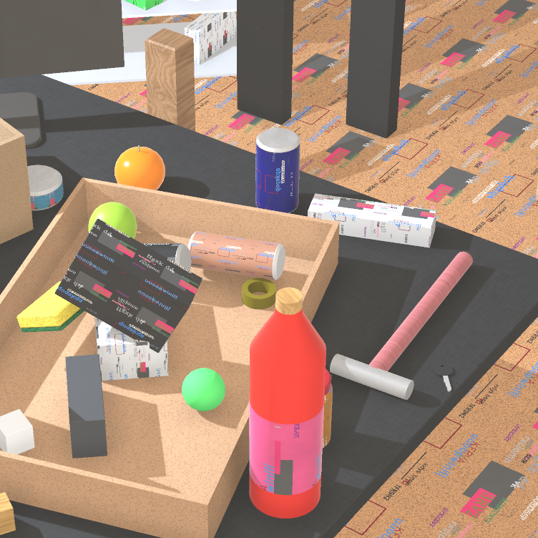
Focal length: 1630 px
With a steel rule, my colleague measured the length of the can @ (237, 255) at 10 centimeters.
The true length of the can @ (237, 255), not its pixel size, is 10 centimeters.
